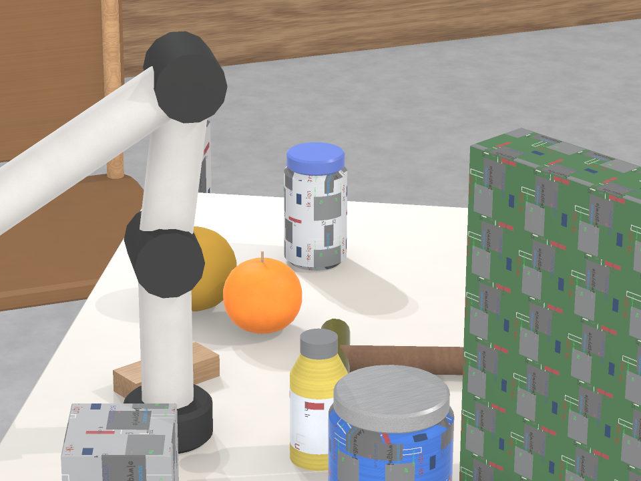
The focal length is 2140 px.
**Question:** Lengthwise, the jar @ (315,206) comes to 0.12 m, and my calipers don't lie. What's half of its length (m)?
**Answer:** 0.06

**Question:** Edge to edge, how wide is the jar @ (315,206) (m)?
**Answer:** 0.06

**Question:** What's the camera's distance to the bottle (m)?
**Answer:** 1.64

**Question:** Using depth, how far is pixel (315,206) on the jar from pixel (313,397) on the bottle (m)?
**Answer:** 0.38

